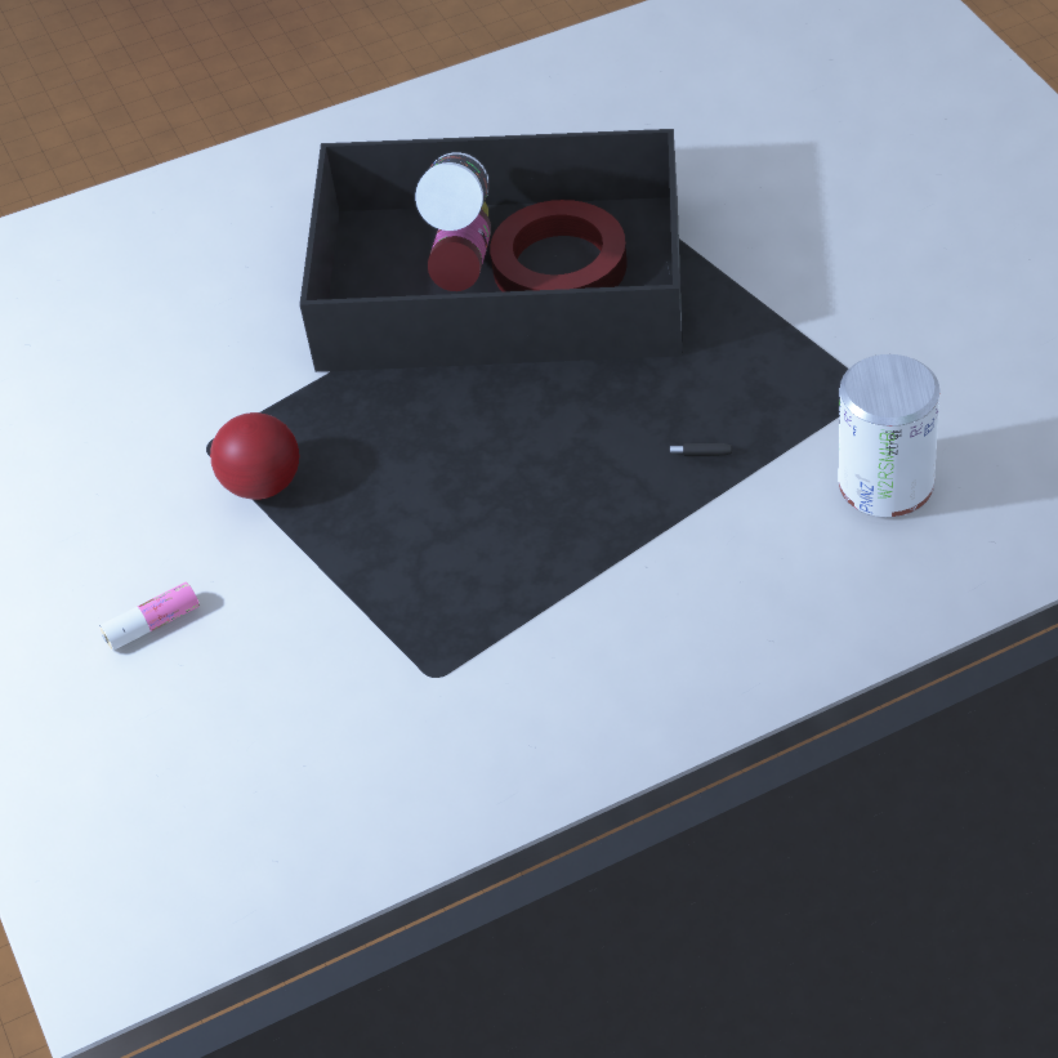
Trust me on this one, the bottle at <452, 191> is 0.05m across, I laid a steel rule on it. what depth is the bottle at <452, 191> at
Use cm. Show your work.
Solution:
Physical span = 5.0 cm (your figure)
Endpoints: (424, 175), (480, 207)
Apparent span = √((480 − 424)² + (207 − 175)²) = 64 px
Focal length ≈ 2240 px
Depth = focal length × physical span ÷ apparent span = 2240 × 5.0 ÷ 64 = 175.0 cm
